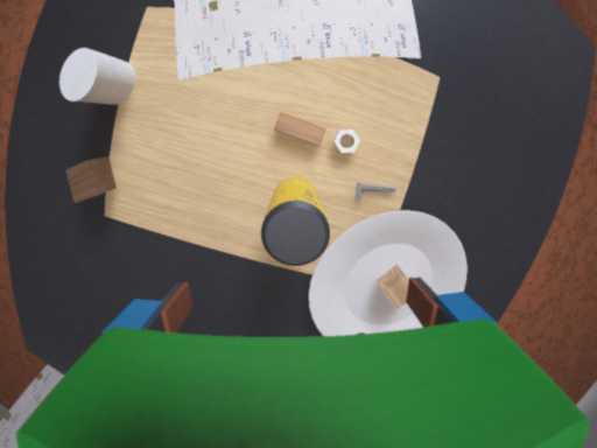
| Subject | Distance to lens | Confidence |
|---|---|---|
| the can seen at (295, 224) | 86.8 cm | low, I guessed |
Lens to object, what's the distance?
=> 21.1 cm.
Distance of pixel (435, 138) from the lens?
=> 32.2 cm.
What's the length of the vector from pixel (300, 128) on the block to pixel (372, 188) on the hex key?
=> 11 cm.
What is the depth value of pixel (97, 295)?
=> 38.7 cm.
